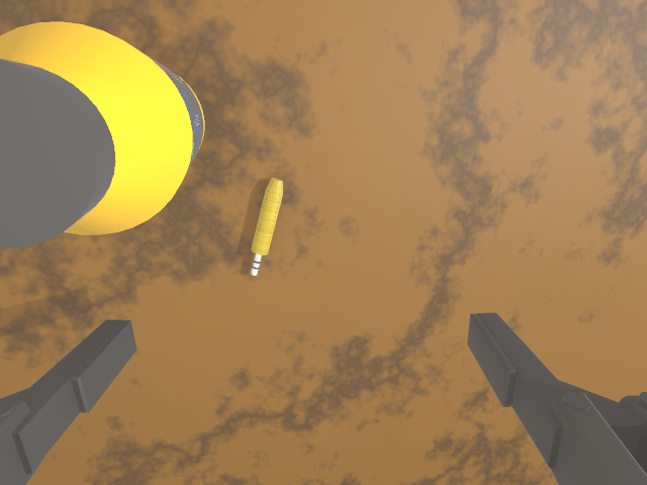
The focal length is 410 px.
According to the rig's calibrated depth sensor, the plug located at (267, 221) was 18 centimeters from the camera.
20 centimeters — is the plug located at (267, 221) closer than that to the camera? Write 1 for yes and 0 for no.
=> 1
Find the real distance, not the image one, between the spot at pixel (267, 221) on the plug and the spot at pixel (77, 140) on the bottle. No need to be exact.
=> I get 13 centimeters.
